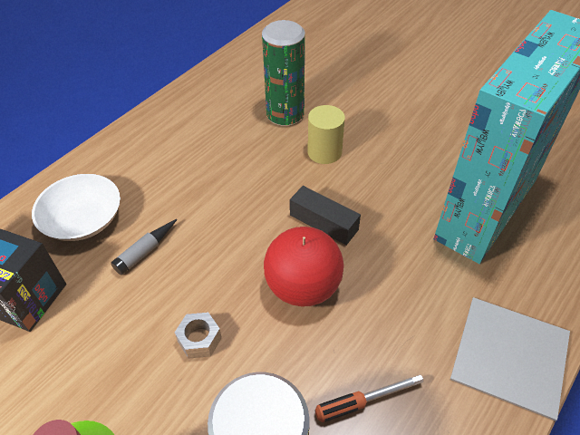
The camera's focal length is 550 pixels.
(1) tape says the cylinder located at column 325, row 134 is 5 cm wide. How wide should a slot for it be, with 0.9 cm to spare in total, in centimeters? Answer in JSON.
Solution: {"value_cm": 5.9}
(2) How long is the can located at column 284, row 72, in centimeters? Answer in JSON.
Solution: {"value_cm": 16.1}
